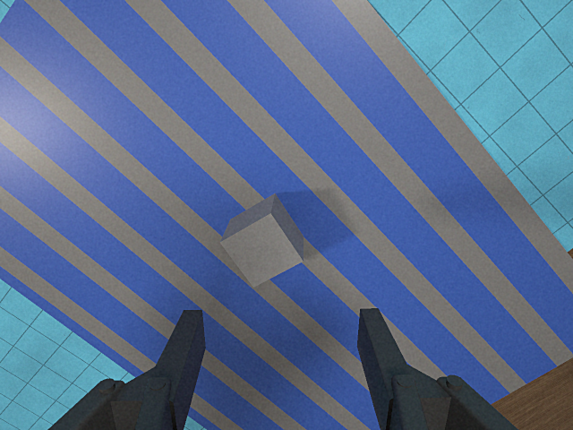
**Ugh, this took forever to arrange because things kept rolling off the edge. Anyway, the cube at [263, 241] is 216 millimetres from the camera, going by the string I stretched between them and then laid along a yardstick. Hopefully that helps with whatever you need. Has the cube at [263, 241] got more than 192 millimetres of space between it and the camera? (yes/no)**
yes

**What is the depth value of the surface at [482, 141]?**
The depth is 226 millimetres.

